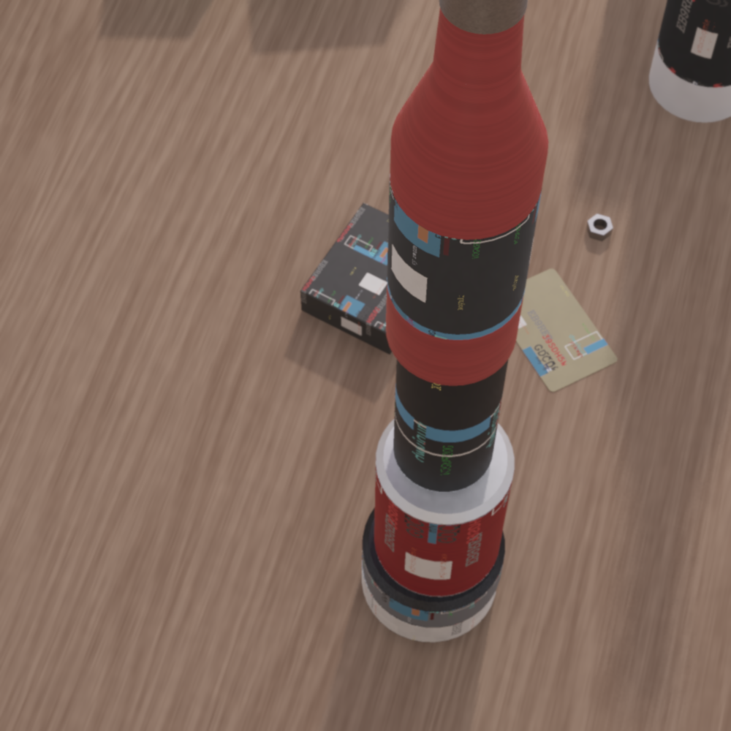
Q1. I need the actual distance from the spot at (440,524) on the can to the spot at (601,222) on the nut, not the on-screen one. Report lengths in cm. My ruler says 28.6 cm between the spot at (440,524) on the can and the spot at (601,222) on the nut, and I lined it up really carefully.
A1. 28.6 cm

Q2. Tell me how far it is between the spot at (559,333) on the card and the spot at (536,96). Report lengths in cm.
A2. 15.8 cm

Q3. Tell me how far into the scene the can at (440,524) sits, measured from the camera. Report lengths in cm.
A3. 61.9 cm

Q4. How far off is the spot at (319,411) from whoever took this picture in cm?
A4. 79.4 cm

